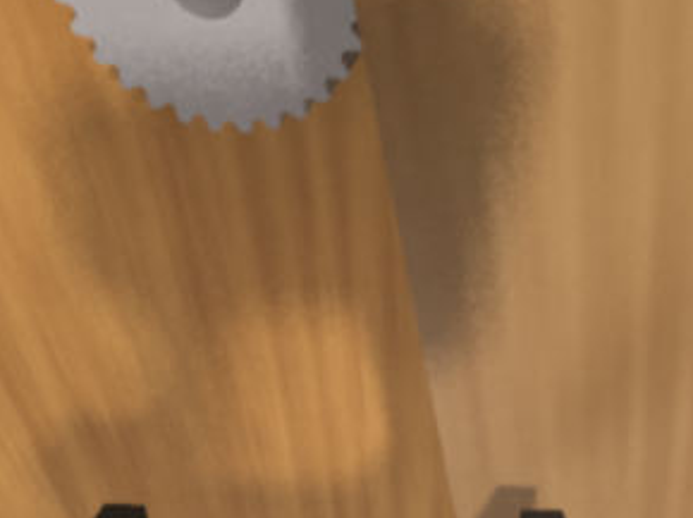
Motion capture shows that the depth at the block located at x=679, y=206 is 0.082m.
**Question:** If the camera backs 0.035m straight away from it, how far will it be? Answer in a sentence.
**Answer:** That comes to 0.117m.

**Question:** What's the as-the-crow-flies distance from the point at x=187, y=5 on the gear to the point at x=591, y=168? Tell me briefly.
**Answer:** Straight line: 0.089m.

